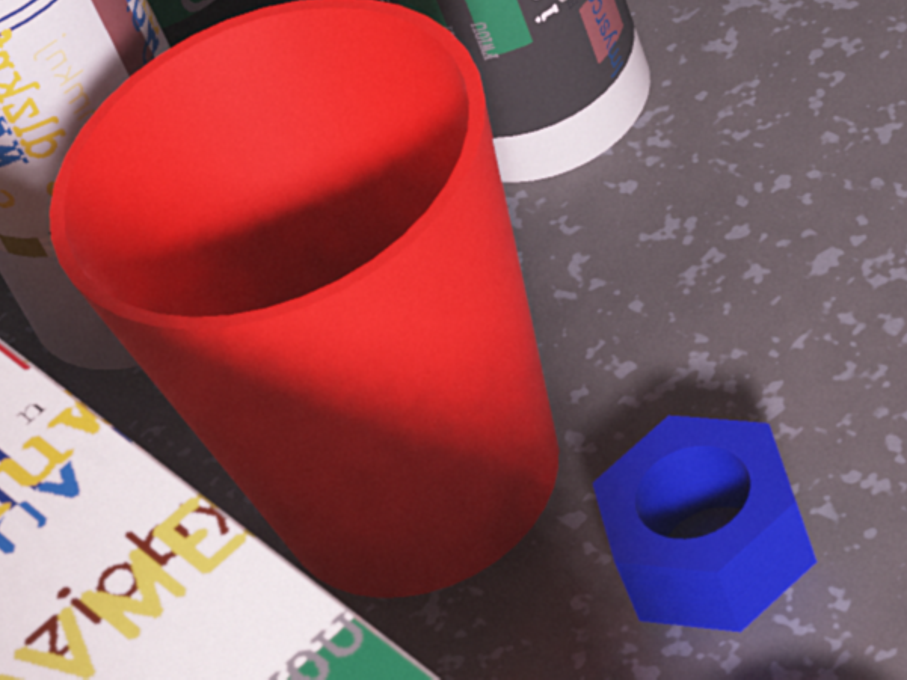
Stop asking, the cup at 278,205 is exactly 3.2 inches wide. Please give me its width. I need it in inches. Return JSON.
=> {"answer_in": 3.2}
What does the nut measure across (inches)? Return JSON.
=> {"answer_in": 1.5}
